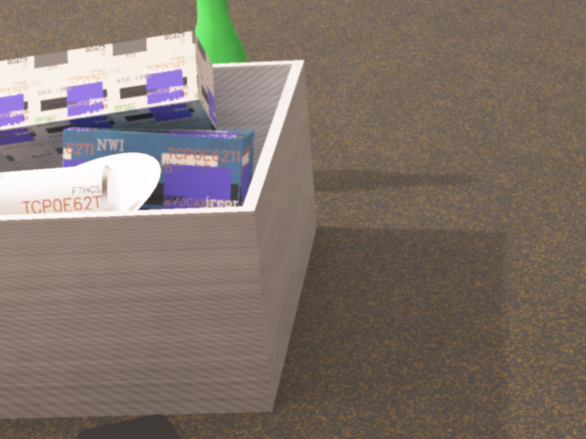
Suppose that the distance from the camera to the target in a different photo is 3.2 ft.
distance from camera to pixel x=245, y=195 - 5.7 ft
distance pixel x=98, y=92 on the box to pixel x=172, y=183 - 0.4 ft
